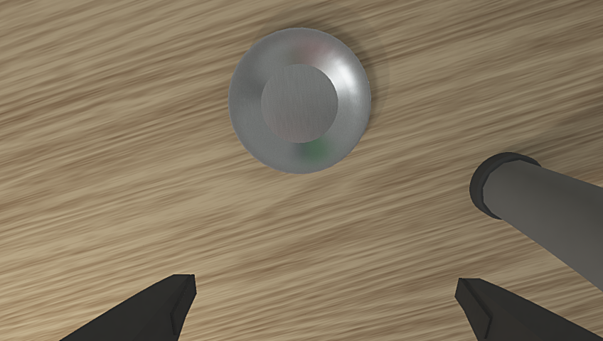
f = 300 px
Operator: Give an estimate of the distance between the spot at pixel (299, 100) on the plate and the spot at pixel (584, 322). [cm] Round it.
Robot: ~56 cm
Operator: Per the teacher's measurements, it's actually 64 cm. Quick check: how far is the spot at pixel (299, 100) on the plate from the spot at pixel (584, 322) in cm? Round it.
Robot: 64 cm
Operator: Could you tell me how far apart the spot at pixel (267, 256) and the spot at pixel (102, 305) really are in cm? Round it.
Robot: ~29 cm
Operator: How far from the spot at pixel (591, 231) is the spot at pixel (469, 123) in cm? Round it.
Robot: ~21 cm
